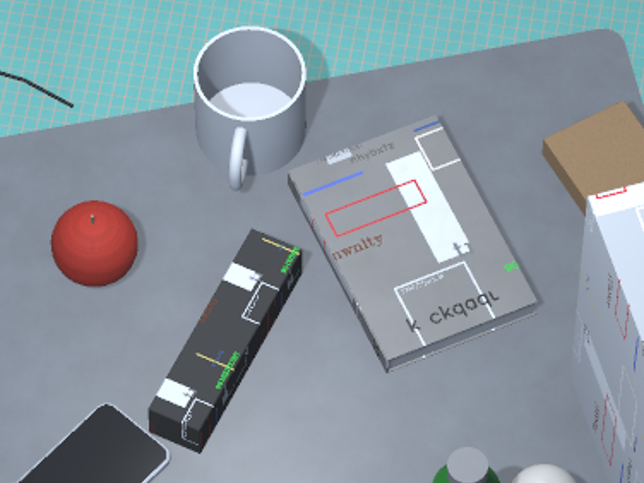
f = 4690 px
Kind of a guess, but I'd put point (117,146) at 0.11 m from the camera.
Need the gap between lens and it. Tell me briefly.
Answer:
The camera is 3.72 m from point (117,146).
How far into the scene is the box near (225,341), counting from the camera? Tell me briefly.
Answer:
Estimated at 3.59 m.
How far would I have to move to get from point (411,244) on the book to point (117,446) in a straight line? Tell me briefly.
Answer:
My estimate is 0.28 m.
